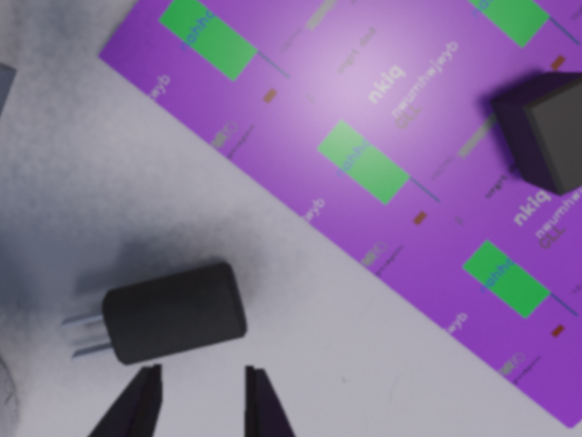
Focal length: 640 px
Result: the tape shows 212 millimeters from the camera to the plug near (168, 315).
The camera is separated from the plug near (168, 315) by 212 millimeters.
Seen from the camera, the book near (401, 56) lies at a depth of 207 millimeters.
